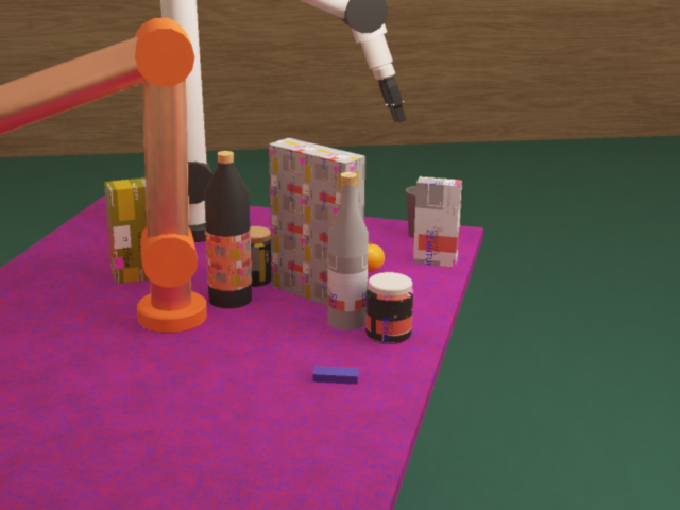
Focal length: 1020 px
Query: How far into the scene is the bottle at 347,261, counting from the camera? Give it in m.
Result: The depth is 1.91 m.
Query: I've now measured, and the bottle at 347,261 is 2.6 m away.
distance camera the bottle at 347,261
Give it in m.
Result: 2.6 m from the camera.
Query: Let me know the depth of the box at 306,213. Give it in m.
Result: That's 2.75 m.
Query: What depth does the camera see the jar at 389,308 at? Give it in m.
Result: 2.55 m.
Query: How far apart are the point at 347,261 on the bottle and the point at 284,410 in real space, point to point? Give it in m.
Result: It comes to 0.47 m.
